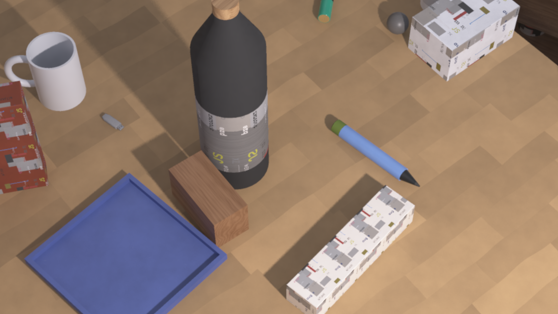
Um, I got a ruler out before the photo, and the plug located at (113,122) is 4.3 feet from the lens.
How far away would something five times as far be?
That comes to 21.5 feet.
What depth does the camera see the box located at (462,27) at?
4.3 feet.
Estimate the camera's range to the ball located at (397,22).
That's 4.5 feet.
